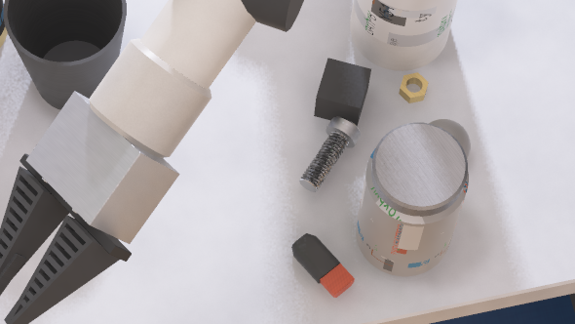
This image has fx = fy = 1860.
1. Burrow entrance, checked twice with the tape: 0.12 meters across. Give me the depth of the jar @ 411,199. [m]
1.24 meters.
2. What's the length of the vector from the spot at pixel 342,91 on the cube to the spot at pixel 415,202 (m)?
0.16 meters.
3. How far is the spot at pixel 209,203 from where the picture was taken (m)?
1.38 meters.
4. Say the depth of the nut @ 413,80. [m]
1.42 meters.
